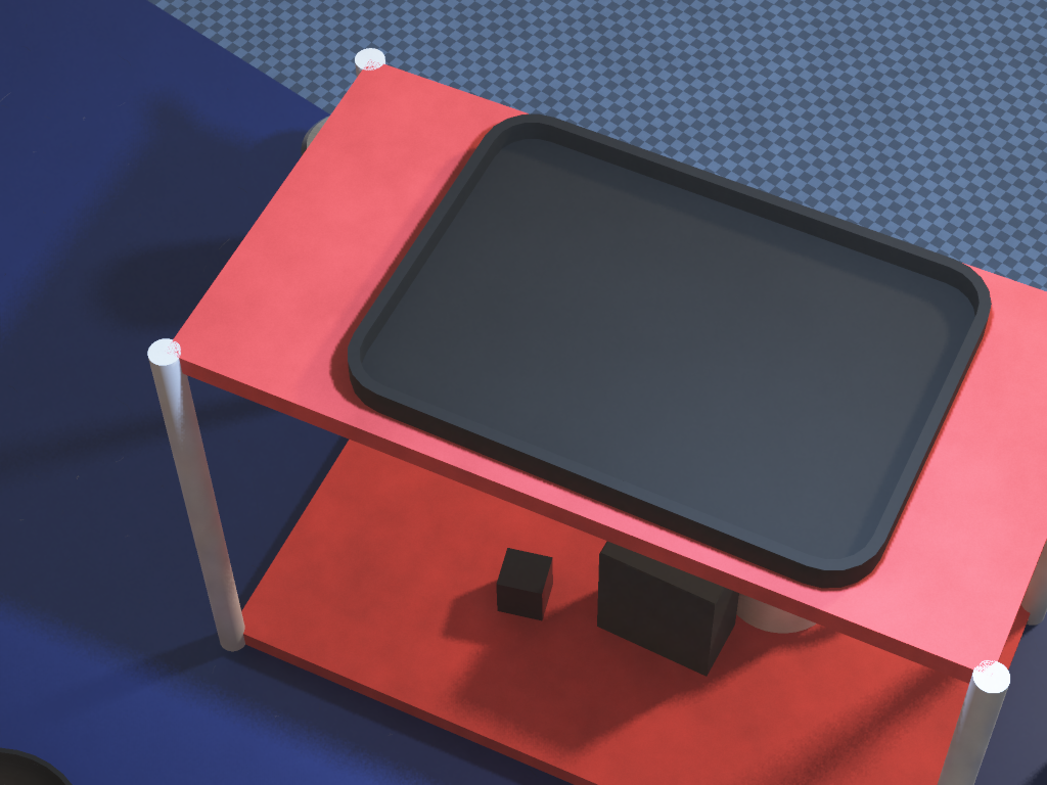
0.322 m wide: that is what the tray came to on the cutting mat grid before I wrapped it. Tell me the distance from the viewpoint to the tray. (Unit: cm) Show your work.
Actual size ≈ 32.2 cm (from the question)
Edges: (418, 236), (934, 443)
Size in the image = √((934 - 418)² + (443 - 236)²) = 556 px
Focal length ≈ 2230 px
Depth = focal length × actual size / size in the image = 2230 × 32.2 / 556 = 129.1 cm
